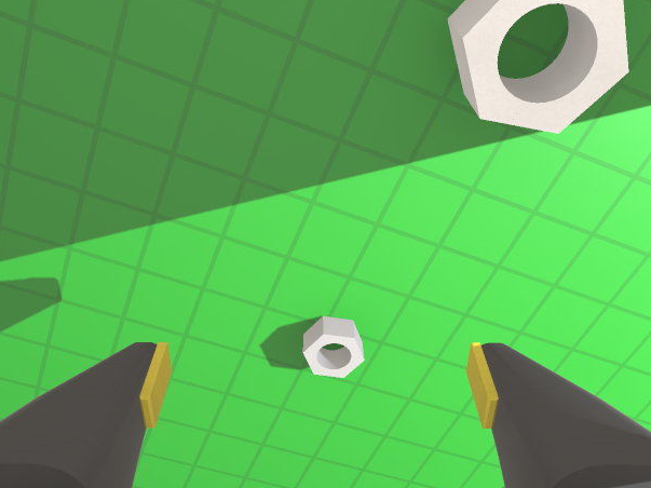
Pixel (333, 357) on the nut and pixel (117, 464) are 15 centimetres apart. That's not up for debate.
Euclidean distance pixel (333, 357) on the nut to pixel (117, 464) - 15 centimetres
